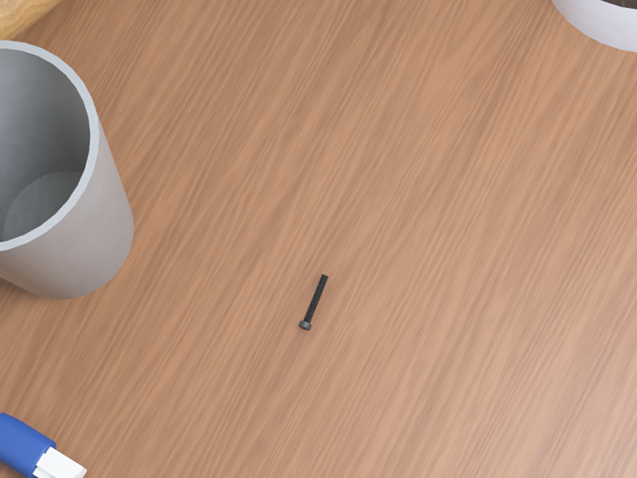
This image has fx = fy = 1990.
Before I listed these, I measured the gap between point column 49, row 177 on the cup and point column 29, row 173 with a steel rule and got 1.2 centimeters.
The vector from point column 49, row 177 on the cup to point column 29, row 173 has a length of 1.2 centimeters.
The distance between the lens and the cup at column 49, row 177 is 104.1 centimeters.
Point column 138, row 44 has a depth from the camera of 106.3 centimeters.
